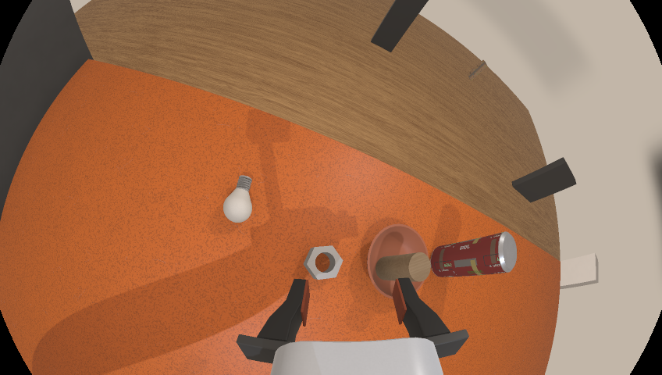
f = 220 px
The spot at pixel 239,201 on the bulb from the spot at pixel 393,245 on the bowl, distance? 21.4 cm
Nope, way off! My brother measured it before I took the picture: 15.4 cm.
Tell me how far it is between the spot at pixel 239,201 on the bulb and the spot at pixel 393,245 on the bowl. 15.4 cm
